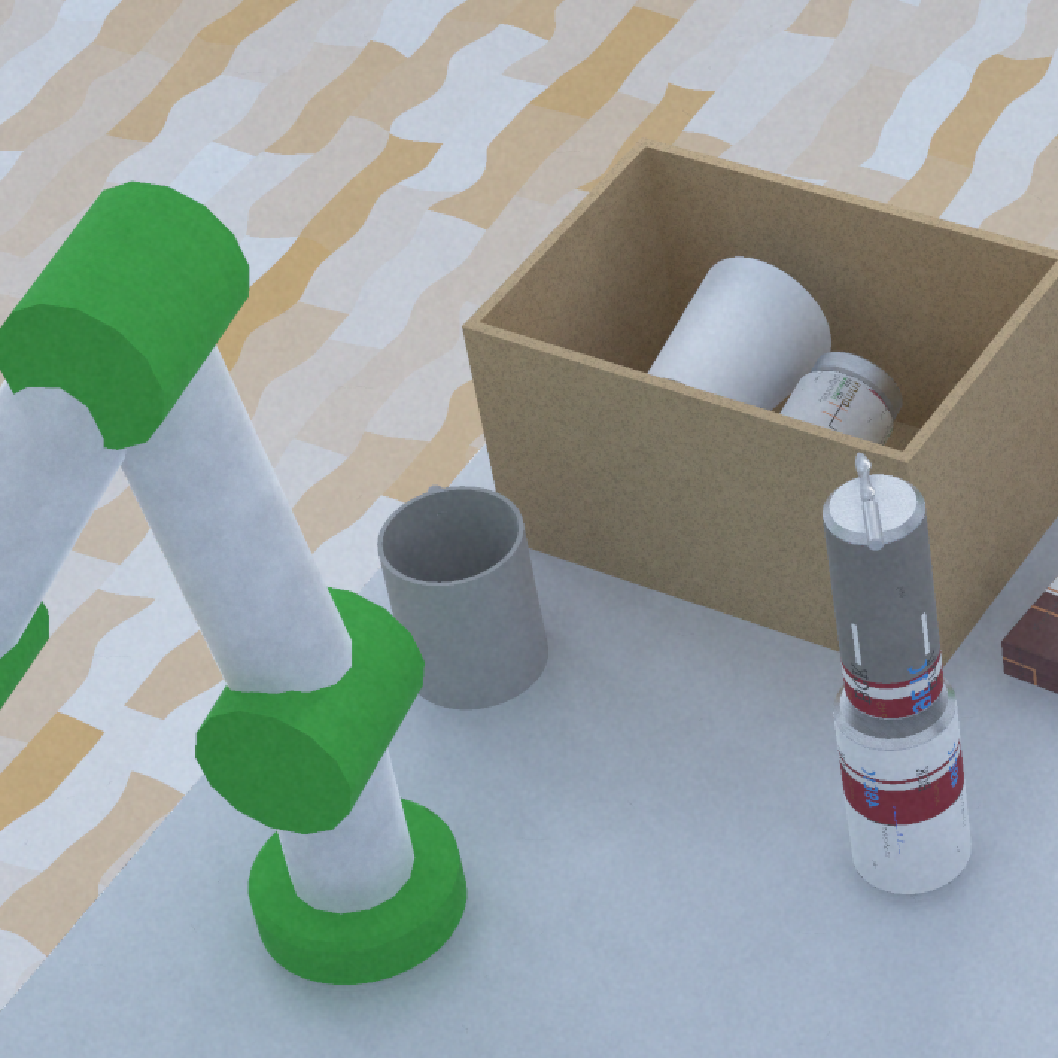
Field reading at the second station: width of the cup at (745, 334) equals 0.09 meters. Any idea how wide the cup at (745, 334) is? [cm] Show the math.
Real size = 9.0 cm (your figure)
No estimate is needed, so the answer is 9.0 cm.
